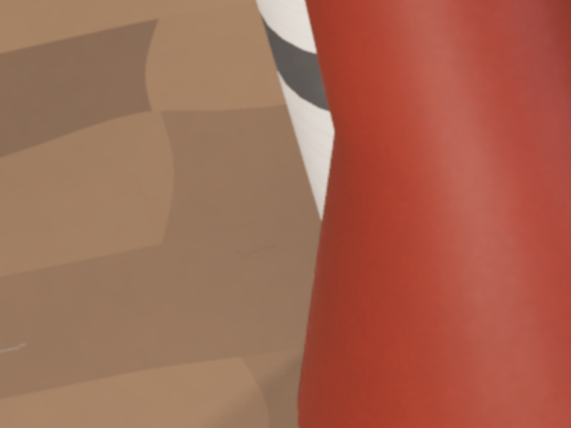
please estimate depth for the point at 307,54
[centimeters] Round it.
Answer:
57 cm
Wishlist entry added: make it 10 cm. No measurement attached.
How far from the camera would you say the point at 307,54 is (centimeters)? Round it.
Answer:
57 cm
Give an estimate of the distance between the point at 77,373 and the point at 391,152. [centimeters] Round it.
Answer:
29 cm
